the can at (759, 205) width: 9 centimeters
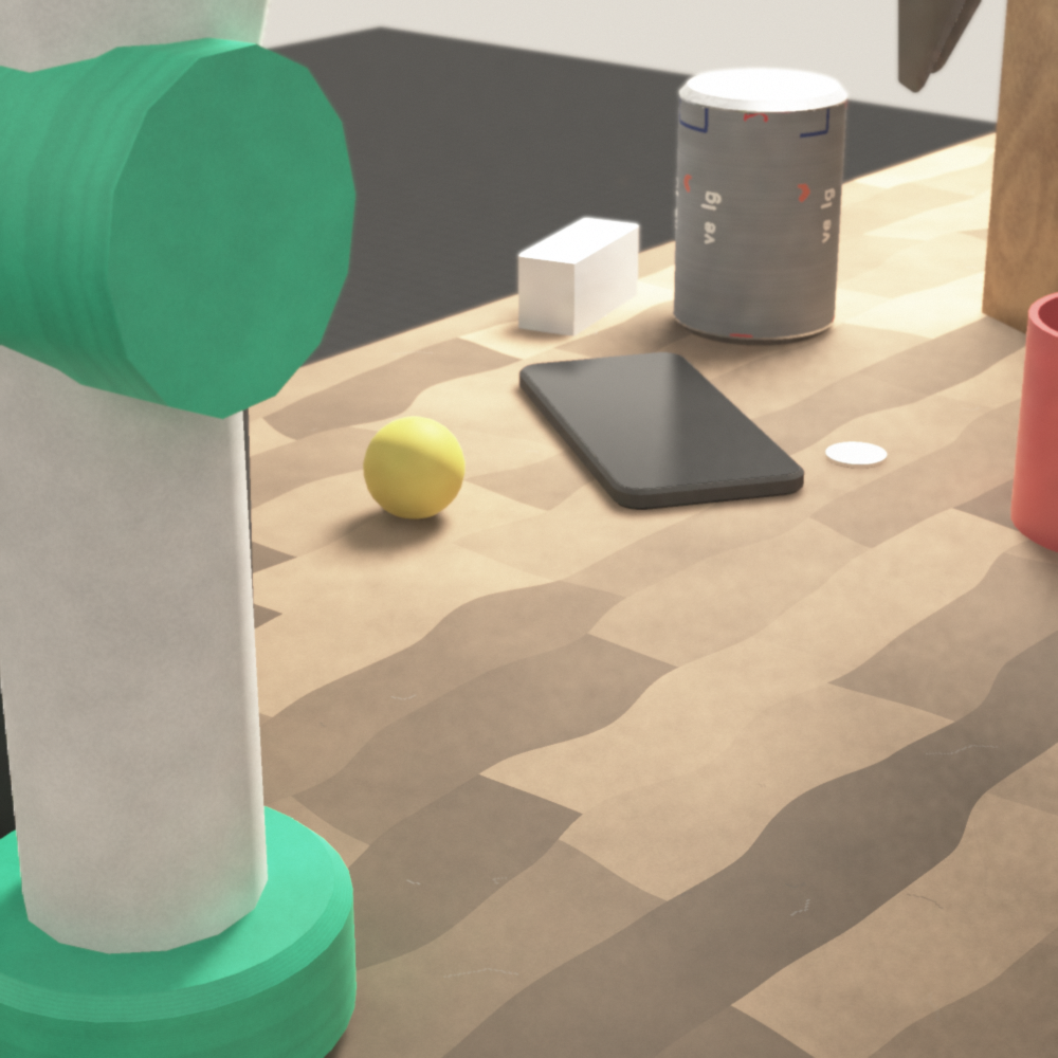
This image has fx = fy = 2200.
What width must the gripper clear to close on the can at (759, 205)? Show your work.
Physical size = 9.0 cm (given)
So the width is 9.0 cm.
